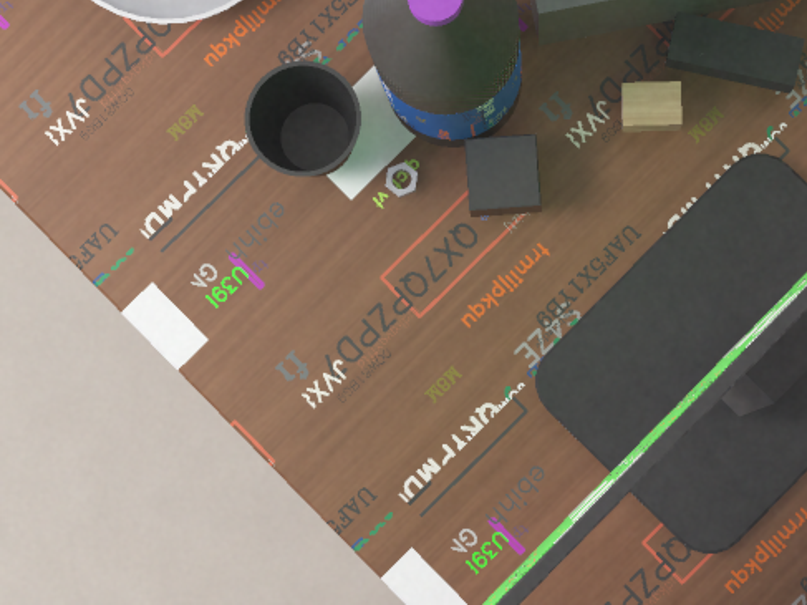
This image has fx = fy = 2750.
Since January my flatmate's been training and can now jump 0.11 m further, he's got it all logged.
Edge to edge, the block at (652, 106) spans 0.04 m.
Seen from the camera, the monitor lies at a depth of 1.75 m.
